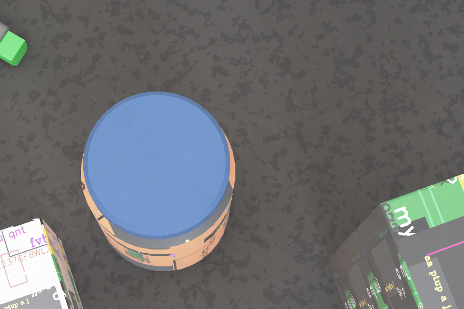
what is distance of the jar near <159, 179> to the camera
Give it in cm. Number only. 46.2
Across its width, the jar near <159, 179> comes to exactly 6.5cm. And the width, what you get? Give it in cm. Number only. 6.5
